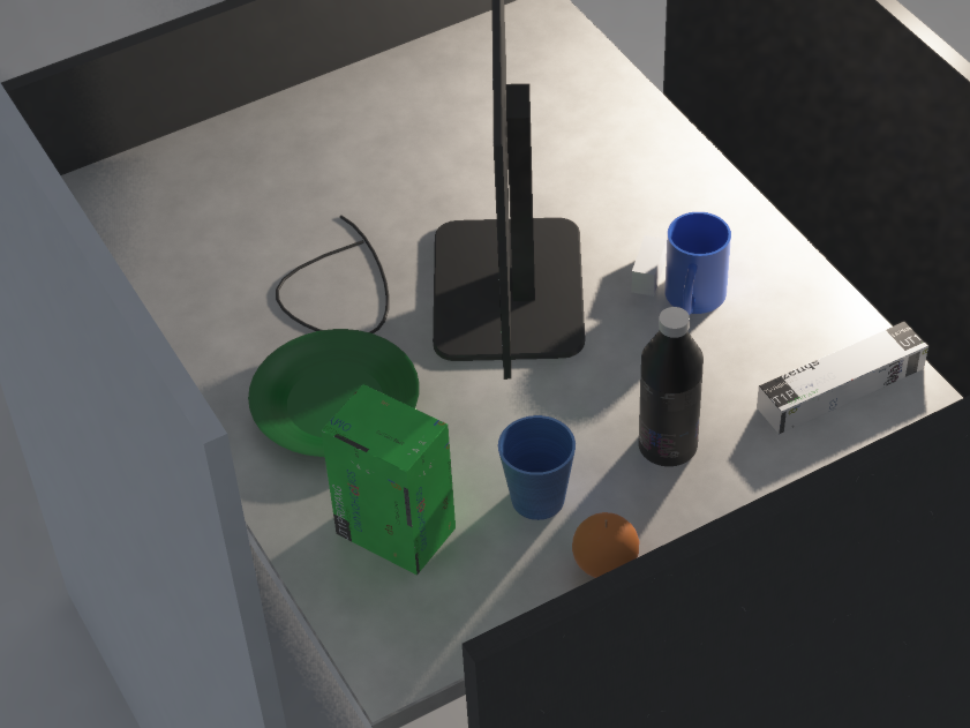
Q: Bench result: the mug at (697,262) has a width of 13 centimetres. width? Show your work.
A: Real size = 13.0 cm (from the question)
No estimate is needed, so the answer is 13.0 cm.
